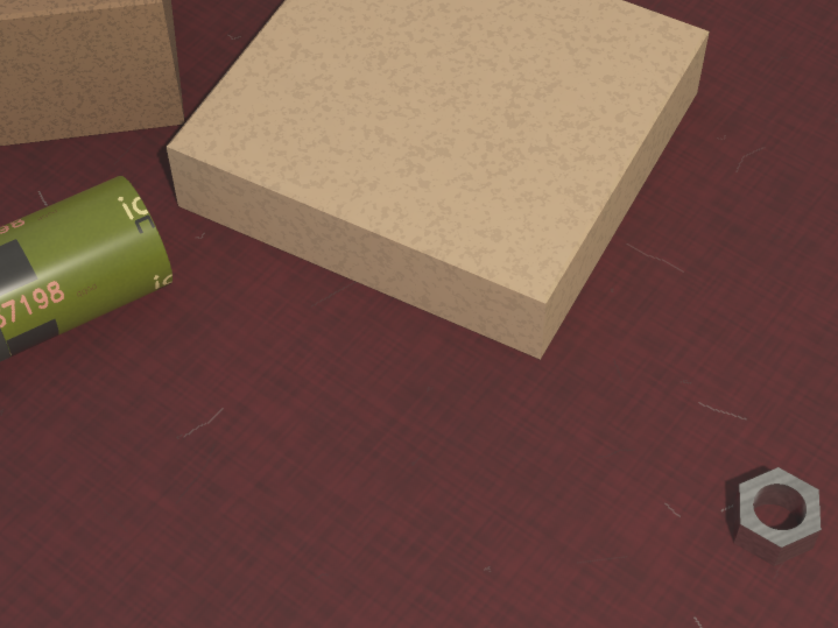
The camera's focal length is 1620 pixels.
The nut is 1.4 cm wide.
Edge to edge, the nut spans 1.4 cm.
